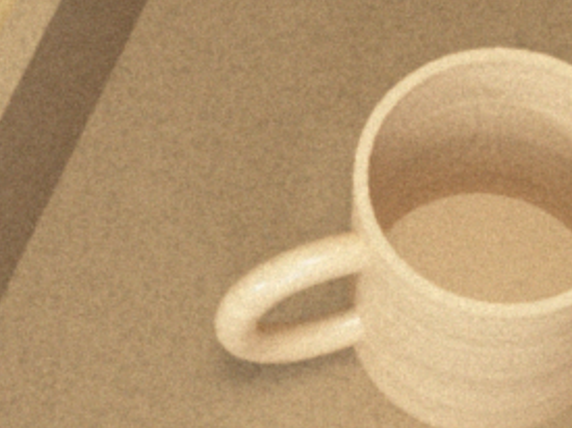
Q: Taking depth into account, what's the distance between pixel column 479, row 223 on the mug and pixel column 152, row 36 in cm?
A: 10.5 cm
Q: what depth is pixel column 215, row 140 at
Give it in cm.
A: 67.6 cm
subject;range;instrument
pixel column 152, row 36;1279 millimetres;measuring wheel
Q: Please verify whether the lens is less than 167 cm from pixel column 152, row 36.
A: yes
